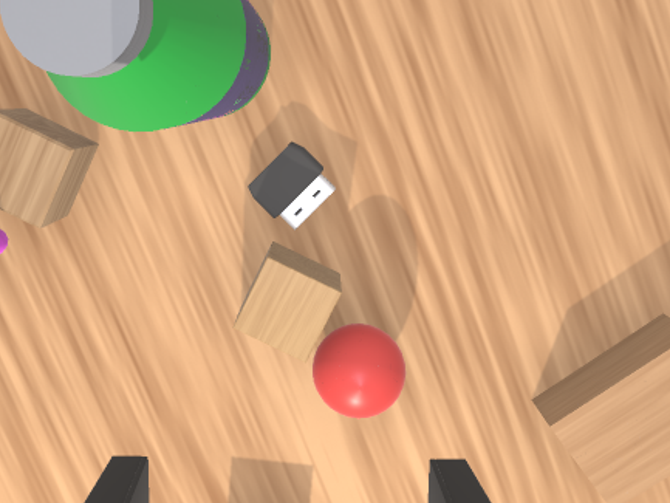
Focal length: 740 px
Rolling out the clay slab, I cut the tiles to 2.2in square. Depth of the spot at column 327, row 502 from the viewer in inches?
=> 15.1in.
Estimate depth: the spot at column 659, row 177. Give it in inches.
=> 13.9in.
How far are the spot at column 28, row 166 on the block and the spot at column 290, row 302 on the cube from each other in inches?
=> 5in.
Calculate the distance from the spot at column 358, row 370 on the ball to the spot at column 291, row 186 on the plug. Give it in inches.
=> 3.4in.
